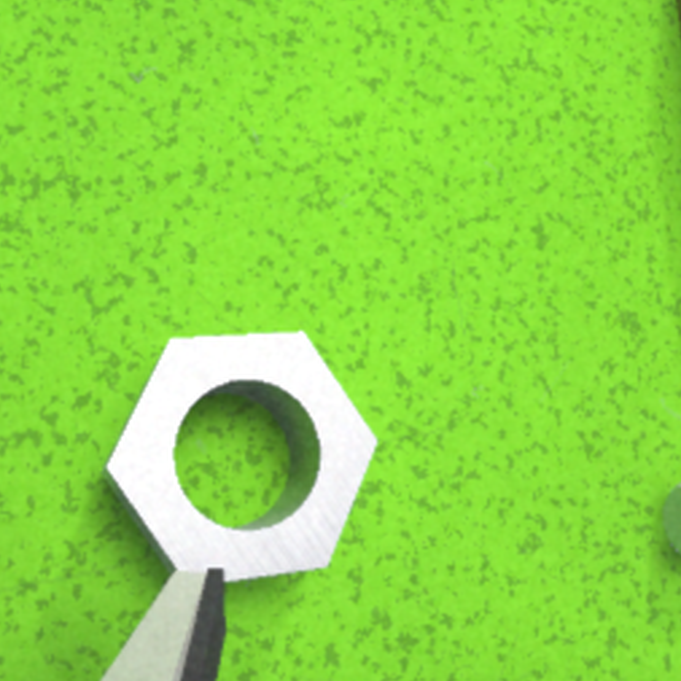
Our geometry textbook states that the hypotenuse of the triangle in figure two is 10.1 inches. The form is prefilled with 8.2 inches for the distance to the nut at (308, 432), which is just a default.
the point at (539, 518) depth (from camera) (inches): 7
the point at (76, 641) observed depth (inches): 5.7
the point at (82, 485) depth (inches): 5.9
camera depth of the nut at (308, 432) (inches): 5.9
